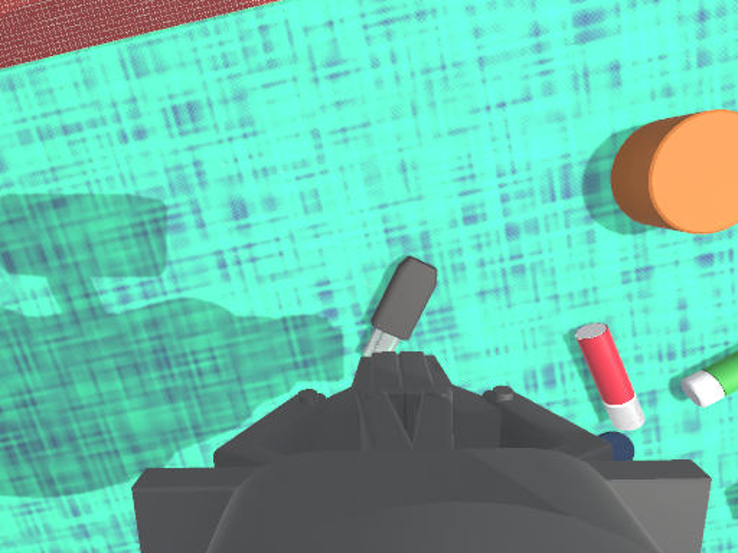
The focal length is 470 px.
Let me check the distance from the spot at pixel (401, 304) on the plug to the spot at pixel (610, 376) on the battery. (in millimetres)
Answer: Around 99 millimetres
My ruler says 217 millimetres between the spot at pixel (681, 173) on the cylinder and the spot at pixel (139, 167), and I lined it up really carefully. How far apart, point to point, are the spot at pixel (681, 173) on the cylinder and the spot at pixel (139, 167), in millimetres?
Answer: 217 millimetres
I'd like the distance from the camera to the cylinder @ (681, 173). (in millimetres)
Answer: Around 173 millimetres
